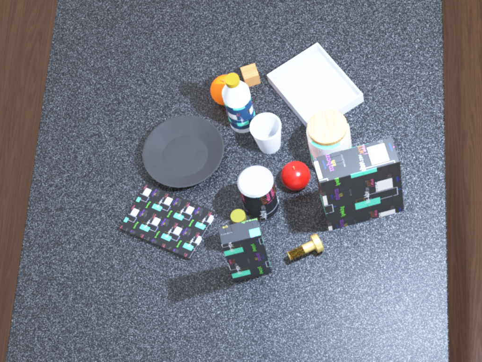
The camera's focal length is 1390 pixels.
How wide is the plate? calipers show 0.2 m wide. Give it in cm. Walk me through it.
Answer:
Real span = 20.0 cm (from the question)
No estimate is needed, so the answer is 20.0 cm.
